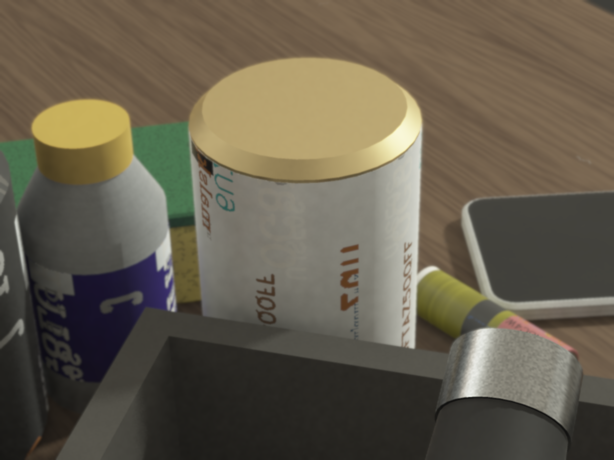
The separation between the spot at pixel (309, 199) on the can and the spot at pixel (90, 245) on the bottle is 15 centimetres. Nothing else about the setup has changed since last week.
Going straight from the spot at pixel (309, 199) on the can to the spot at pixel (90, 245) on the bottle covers 15 centimetres.
